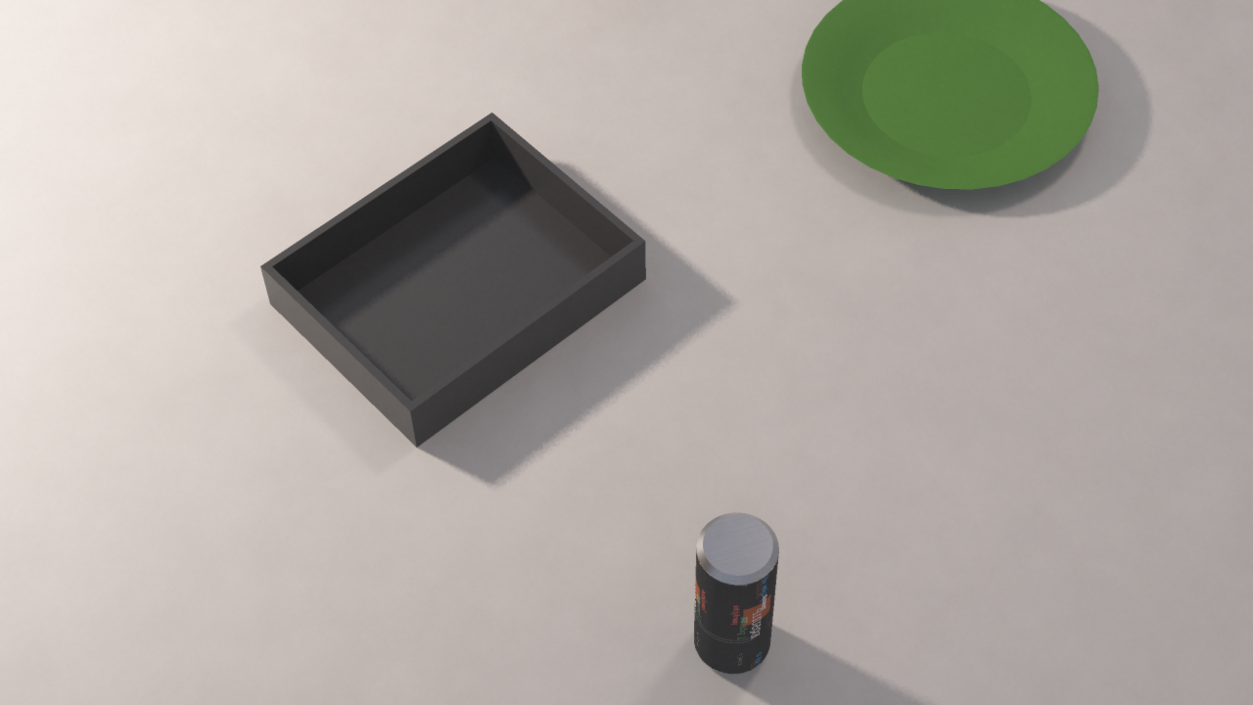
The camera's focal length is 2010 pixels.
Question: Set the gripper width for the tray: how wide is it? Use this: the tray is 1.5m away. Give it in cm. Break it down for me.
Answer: Depth = 150.0 cm (given)
Endpoints: (330, 362), (575, 183)
Size in the image = √((575 - 330)² + (362 - 183)²) = 303 px
Physical size = depth × size in the image / focal length = 150.0 × 303 / 2010 = 22.6 cm
